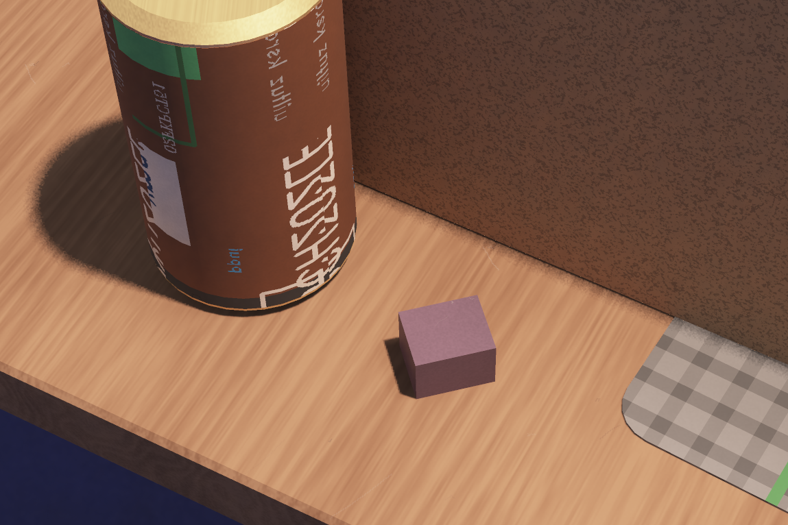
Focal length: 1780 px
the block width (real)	2.7 centimeters
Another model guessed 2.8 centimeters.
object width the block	2.7 centimeters
